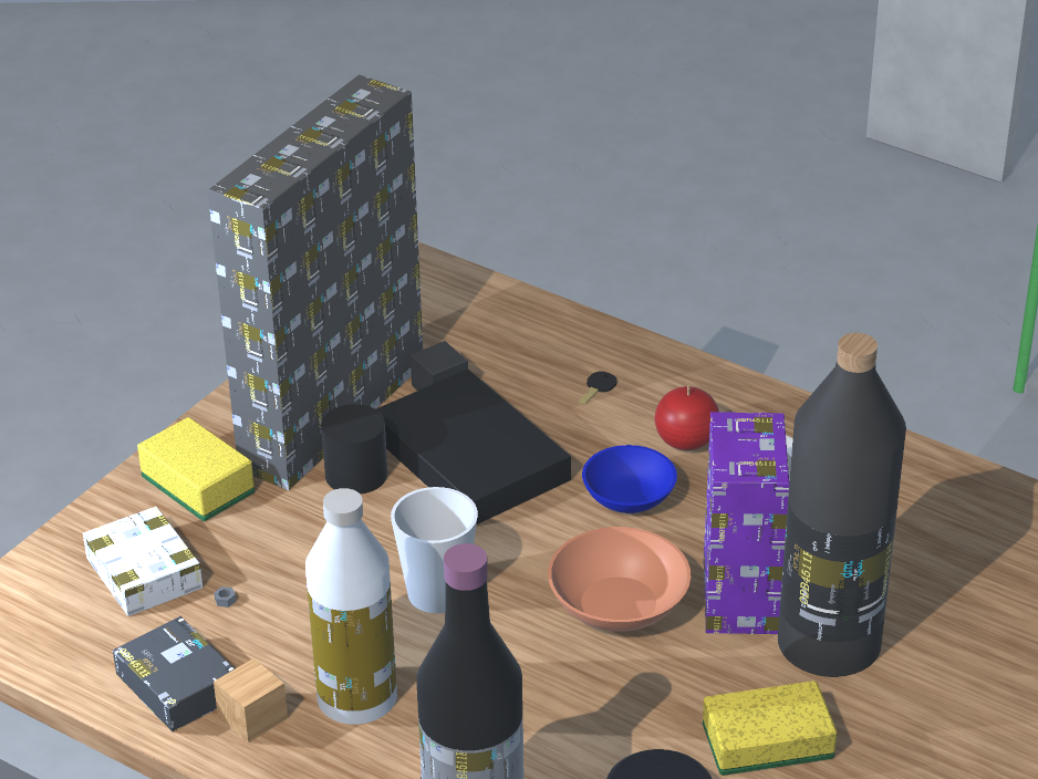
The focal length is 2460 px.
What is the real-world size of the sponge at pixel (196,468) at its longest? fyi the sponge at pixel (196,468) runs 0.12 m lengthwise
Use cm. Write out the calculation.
Actual size ~ 12.0 cm (given)
So the length is 12.0 cm.
